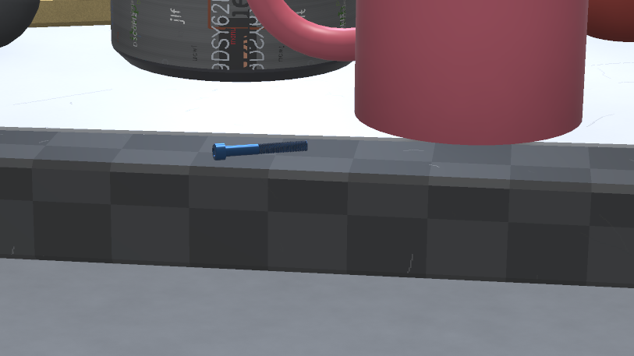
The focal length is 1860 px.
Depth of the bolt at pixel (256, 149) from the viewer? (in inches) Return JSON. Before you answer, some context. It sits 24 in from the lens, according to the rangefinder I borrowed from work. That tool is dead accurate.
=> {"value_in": 24}
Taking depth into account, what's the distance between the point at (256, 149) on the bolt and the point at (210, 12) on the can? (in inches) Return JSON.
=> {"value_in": 3.9}
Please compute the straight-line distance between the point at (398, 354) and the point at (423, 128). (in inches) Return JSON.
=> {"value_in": 79.3}
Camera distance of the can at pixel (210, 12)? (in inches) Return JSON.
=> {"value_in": 27.2}
